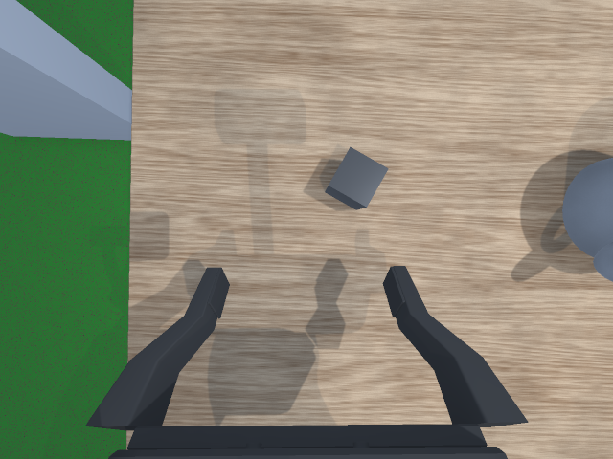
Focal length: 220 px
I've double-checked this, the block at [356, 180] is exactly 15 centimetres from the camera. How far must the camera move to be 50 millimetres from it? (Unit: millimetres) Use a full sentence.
It works out to 100 millimetres.
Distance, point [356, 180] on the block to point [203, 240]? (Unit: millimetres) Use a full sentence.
In the real scene, point [356, 180] on the block and point [203, 240] are separated by 132 millimetres, point to point.
